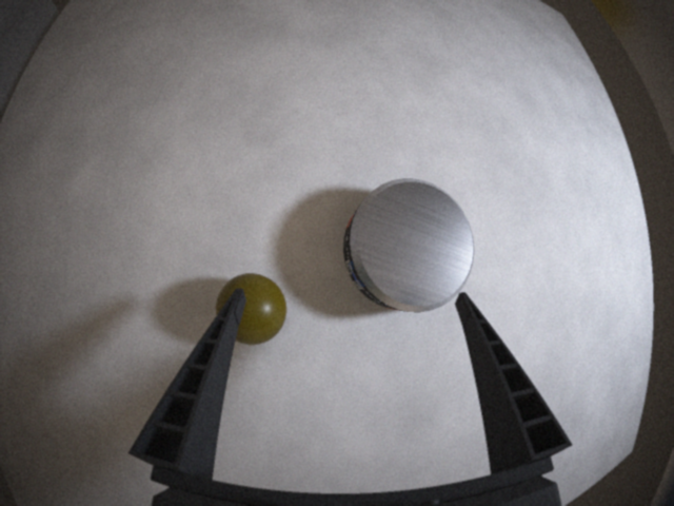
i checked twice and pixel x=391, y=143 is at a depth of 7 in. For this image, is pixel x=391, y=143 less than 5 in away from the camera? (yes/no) No.
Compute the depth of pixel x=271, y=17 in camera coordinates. Approximately 7 in.
